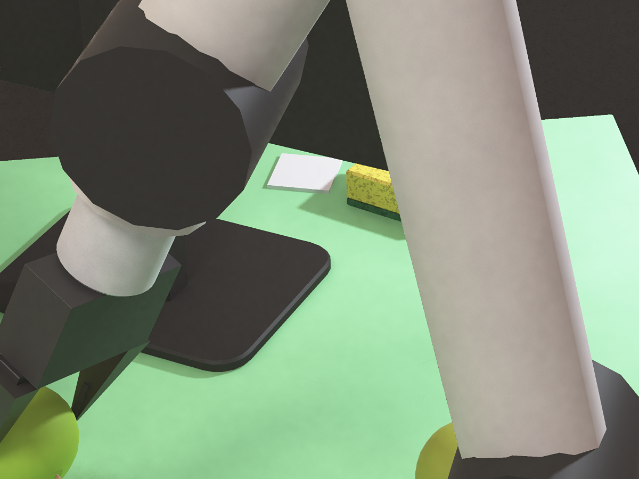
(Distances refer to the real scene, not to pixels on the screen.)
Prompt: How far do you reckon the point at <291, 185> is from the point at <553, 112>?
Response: 79.3 inches.

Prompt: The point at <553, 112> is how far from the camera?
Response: 147.1 inches.

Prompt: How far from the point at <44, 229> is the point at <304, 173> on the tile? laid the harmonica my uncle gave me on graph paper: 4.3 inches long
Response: 8.4 inches.

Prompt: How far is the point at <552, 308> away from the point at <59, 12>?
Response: 21.9 inches.

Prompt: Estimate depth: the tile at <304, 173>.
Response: 70.3 inches.

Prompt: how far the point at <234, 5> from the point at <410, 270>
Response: 24 inches.

